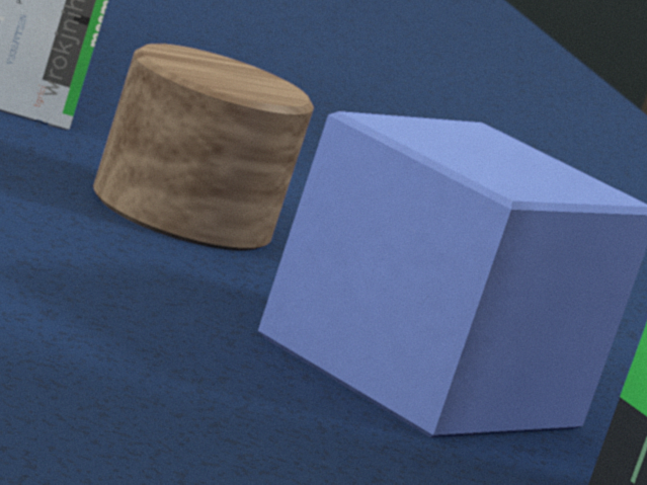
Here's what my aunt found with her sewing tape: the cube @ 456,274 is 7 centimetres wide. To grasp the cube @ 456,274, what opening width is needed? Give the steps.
Actual size ≈ 7.0 cm (given)
There's nothing to calculate: the width is 7.0 cm.
